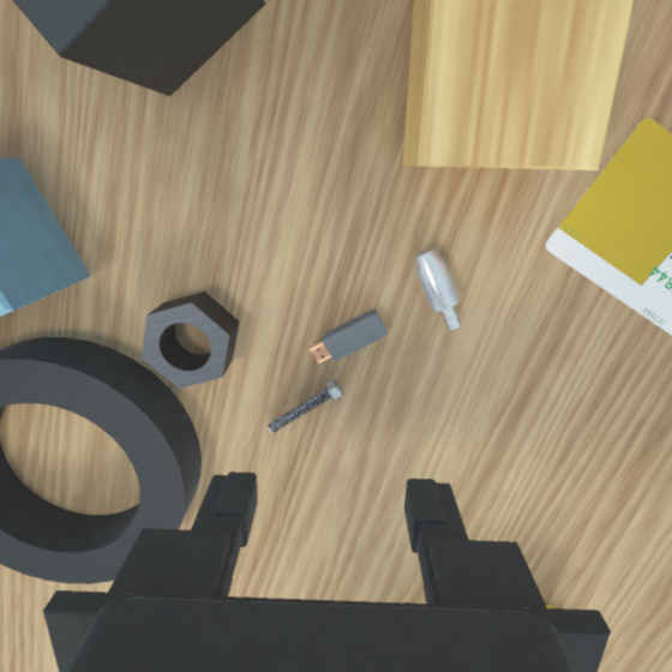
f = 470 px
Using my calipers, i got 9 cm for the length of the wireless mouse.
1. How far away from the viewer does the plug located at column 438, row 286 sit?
17.4 cm
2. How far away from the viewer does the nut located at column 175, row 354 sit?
19 cm
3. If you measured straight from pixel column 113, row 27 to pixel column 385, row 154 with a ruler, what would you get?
9.3 cm
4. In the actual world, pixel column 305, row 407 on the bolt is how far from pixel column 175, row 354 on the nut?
5.8 cm
